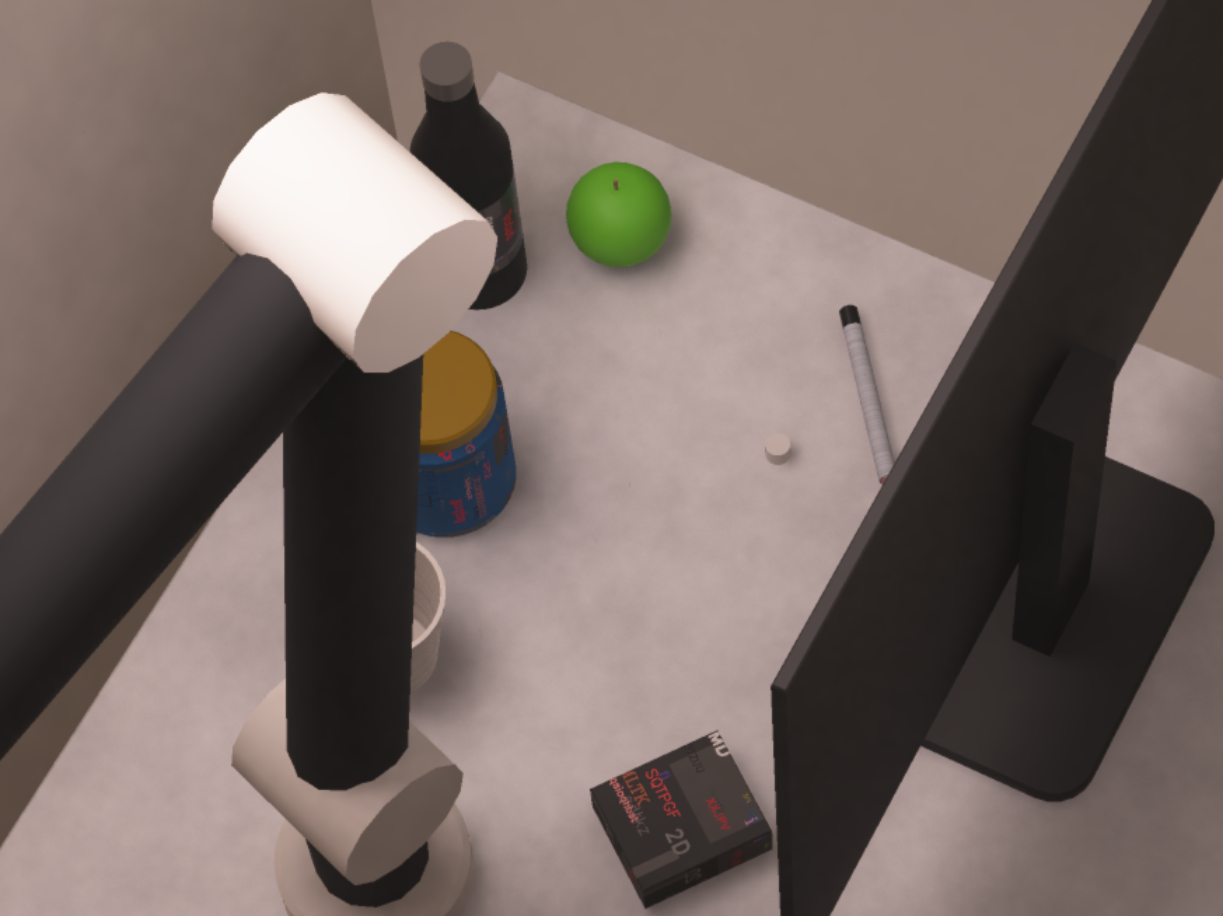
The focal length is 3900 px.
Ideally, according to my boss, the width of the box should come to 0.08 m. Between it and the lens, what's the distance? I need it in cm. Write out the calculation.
True size ≈ 8.3 cm
Edges: (616, 849), (746, 788)
Apparent size = √((746 - 616)² + (849 - 788)²) = 144 px
Distance = focal length · true size / apparent size = 3900 · 8.3 / 144 = 224.8 cm
